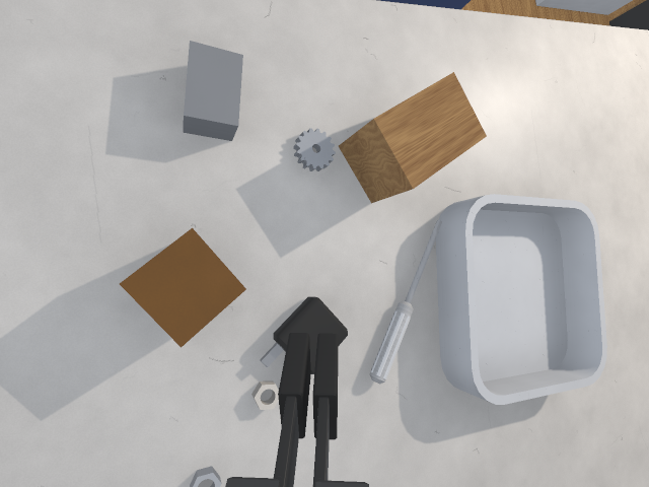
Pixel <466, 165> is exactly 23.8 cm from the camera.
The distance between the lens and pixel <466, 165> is 23.8 cm.
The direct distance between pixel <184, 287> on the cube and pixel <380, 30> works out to 19 cm.
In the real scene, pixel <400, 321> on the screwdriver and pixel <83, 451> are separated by 15.7 cm, point to point.
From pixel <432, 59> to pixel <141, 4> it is 16.9 cm.
